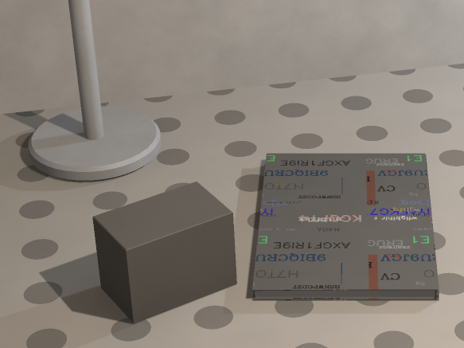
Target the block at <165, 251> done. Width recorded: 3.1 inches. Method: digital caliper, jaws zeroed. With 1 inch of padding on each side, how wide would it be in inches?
5.1

